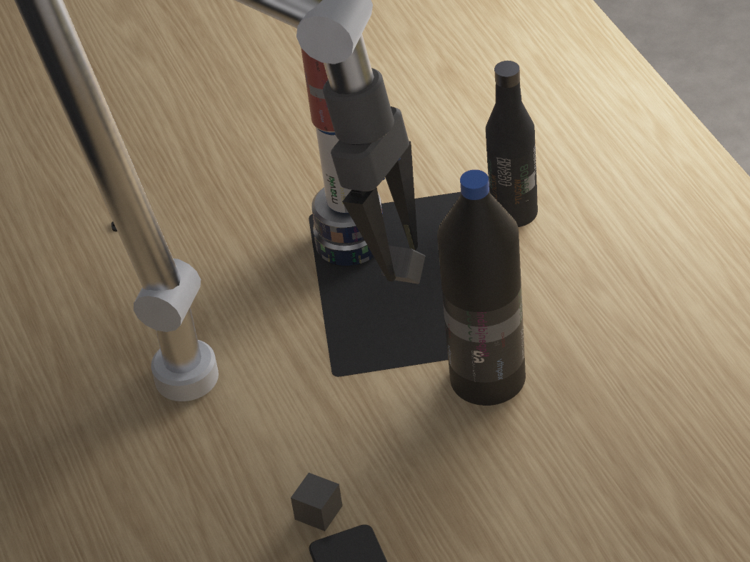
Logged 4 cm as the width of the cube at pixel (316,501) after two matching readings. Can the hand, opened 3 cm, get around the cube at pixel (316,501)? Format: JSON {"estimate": false}
